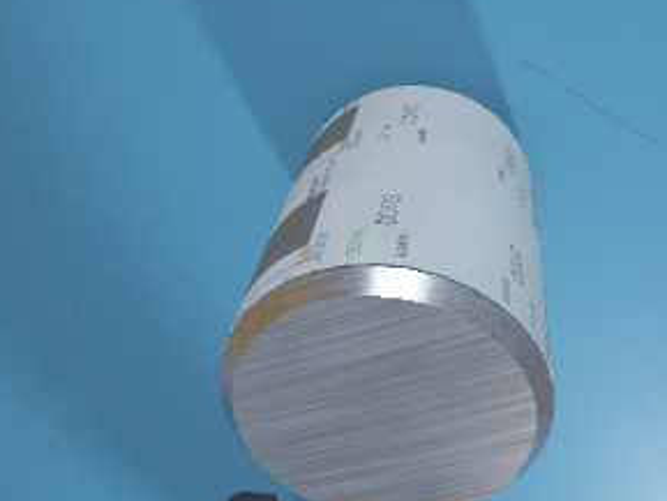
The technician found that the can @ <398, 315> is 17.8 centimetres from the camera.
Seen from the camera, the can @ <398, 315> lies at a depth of 17.8 centimetres.
